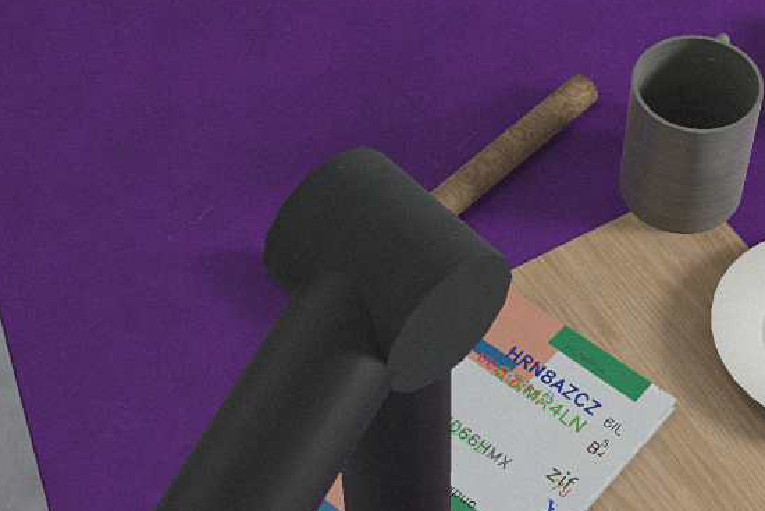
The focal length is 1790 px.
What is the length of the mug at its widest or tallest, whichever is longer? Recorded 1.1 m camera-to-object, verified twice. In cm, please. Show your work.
Depth ≈ 110.0 cm (given)
Opposite edges: (678, 233), (703, 37)
Span in pixels = √((703 - 678)² + (233 - 37)²) = 198 px
Physical span = depth · span in pixels / focal length = 110.0 · 198 / 1790 = 12.2 cm
